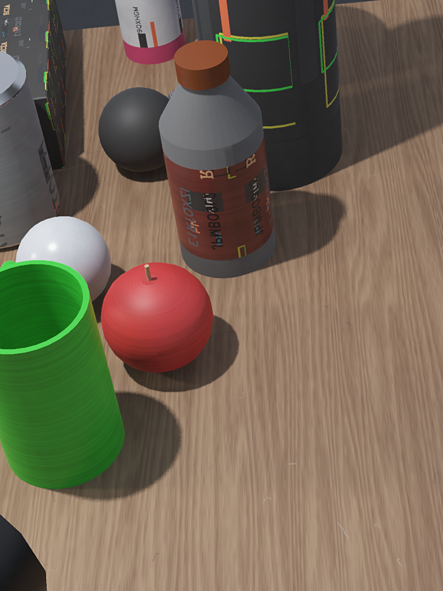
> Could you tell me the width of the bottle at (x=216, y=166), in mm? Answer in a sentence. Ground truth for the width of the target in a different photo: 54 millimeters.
Width-wise, the bottle at (x=216, y=166) comes in at 58 millimeters.
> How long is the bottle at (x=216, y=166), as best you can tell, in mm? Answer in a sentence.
The overall length of the bottle at (x=216, y=166) works out to 147 millimeters.
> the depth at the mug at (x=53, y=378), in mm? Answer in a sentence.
The depth at the mug at (x=53, y=378) is 570 millimeters.
